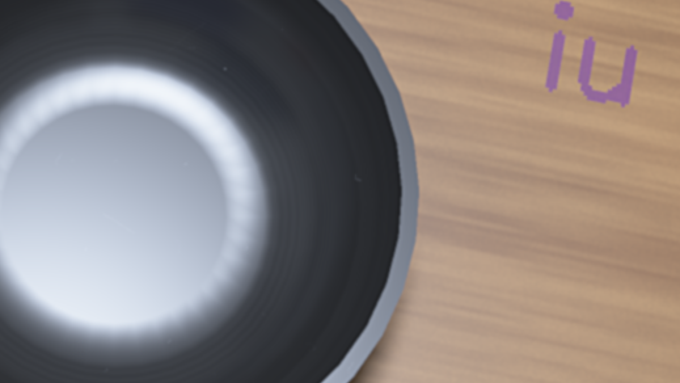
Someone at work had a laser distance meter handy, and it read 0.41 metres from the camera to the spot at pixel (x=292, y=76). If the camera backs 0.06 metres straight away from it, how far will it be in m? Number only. 0.47
